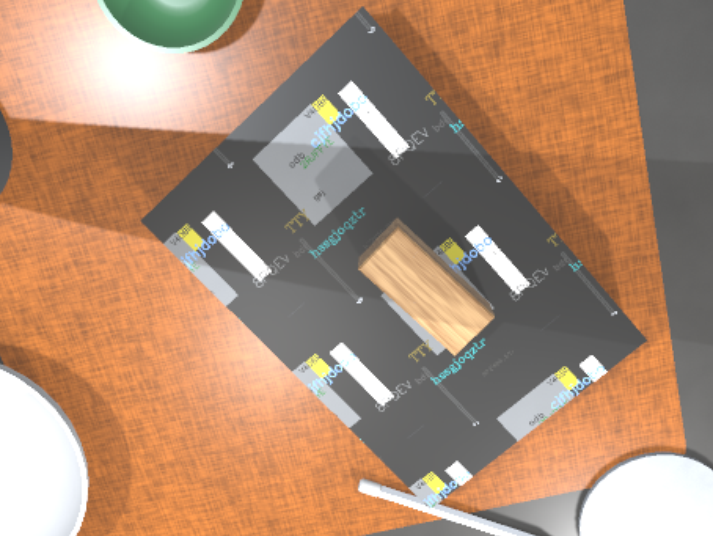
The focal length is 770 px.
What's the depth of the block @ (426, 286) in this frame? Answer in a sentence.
I'd say 40.2 cm.
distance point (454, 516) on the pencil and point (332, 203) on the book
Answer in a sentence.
It comes to 22.4 cm.
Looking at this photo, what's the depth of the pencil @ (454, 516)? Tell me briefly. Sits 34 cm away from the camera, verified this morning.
34 cm, going by the figure you gave.
